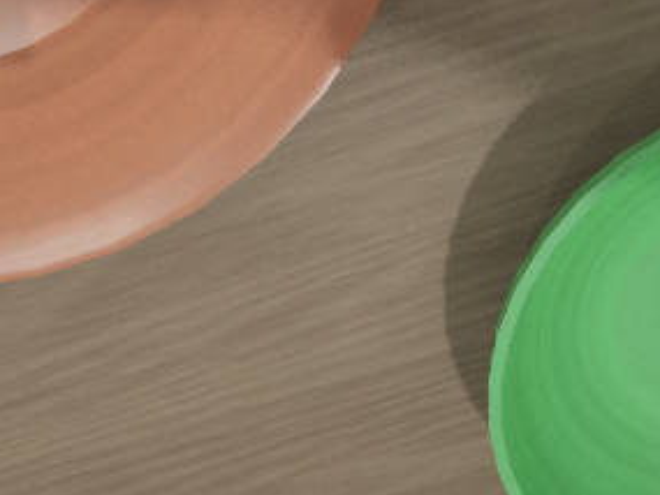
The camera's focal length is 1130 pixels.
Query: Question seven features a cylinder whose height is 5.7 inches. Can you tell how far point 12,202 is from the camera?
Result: 10.4 inches.
